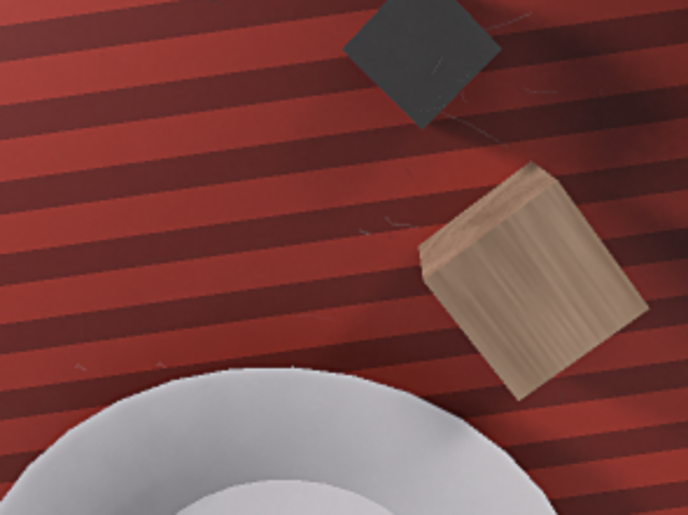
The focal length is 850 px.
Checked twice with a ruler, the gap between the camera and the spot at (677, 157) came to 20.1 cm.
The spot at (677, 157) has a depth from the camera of 20.1 cm.
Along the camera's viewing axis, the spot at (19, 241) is 21.5 cm out.
